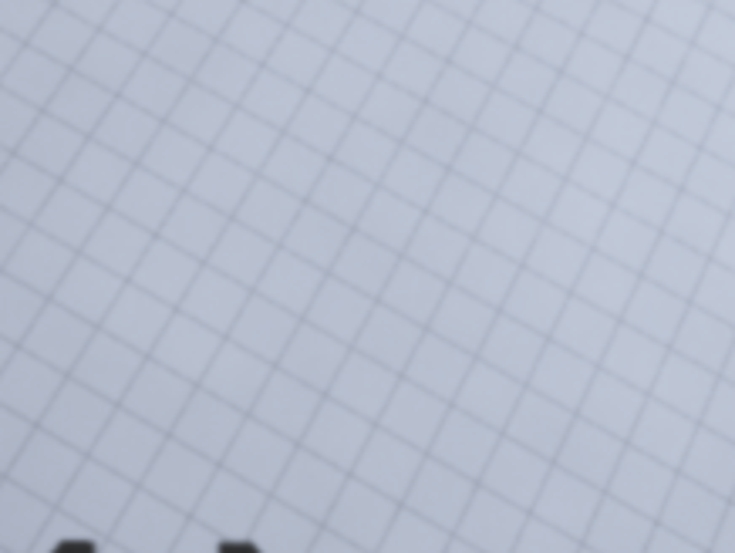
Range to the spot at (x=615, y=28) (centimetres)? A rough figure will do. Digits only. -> 22
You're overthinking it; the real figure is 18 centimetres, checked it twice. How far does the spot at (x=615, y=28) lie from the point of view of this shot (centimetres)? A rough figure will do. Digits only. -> 18
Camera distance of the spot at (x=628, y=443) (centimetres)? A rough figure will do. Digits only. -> 16
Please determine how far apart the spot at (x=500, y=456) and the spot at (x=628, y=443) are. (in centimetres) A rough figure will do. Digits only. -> 2
